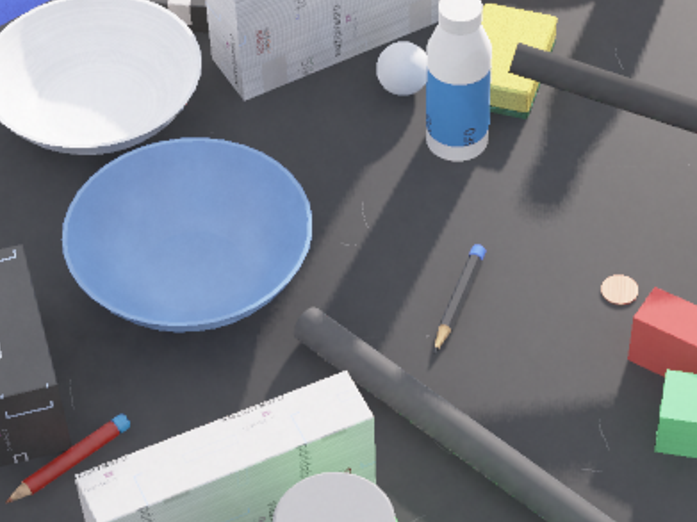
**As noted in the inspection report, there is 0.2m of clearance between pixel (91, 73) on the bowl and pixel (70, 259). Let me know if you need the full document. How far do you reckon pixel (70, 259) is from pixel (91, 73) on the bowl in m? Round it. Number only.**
0.2

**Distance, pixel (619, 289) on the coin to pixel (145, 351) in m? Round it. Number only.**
0.3

